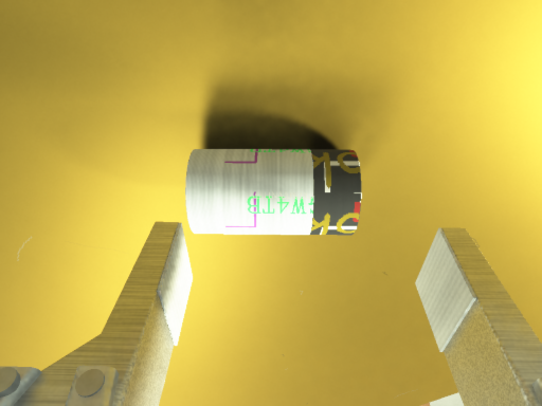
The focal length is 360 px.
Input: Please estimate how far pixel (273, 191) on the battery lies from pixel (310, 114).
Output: 3.5 centimetres
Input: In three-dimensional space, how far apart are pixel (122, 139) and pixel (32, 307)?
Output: 15.5 centimetres
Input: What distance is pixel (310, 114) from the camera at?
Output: 13.5 centimetres
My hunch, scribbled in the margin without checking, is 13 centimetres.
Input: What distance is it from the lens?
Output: 13.5 centimetres
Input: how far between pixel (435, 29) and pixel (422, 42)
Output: 0.5 centimetres
